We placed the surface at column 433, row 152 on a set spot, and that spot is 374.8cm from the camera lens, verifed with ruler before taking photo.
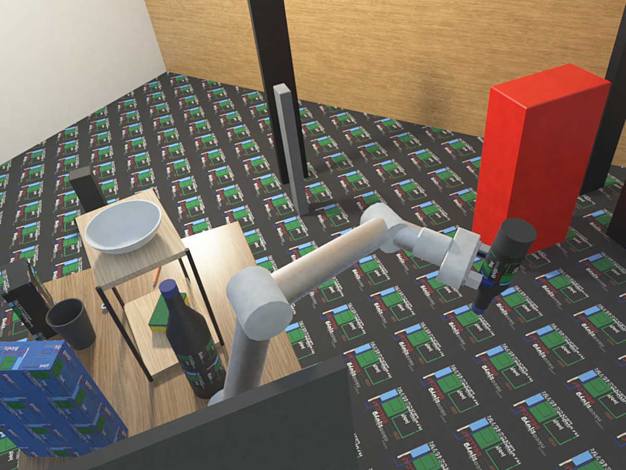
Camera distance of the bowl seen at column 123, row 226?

120cm.

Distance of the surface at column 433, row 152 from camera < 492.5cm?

Yes.

